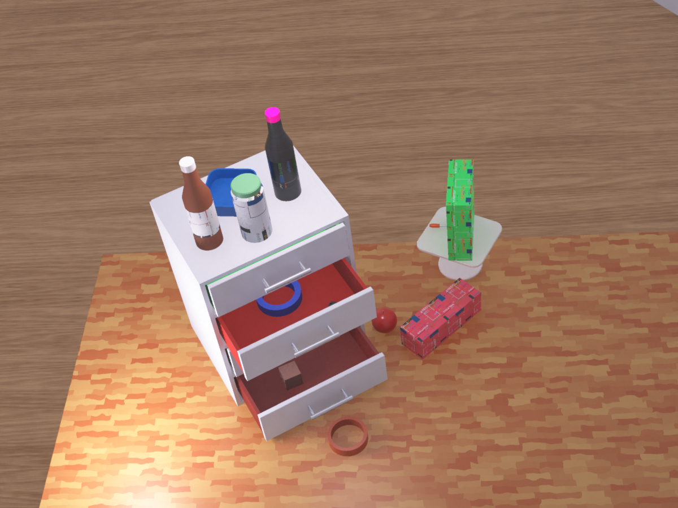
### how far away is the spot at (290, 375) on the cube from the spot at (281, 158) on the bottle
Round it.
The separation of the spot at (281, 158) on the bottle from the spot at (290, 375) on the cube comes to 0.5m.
Based on your figure, 0.5m.

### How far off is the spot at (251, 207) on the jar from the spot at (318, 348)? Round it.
0.5m

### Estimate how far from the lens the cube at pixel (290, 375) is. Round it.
The depth is 2.3m.

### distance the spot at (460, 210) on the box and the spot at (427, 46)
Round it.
It comes to 2m.

